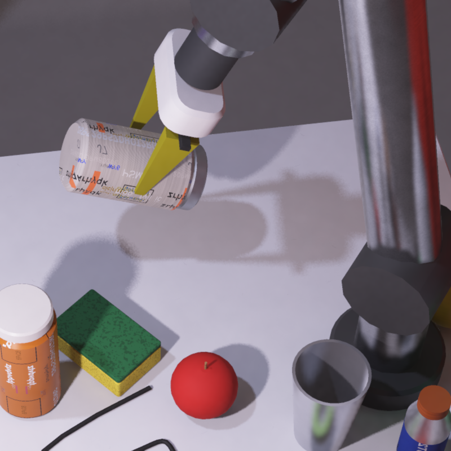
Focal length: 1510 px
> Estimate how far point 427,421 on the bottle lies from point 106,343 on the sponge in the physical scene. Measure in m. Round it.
approximately 0.3 meters
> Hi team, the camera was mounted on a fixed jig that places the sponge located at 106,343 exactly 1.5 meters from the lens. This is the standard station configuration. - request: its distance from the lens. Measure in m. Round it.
1.5 meters
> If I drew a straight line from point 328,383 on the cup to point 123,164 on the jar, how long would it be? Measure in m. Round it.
approximately 0.3 meters
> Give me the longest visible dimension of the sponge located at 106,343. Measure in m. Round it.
approximately 0.1 meters
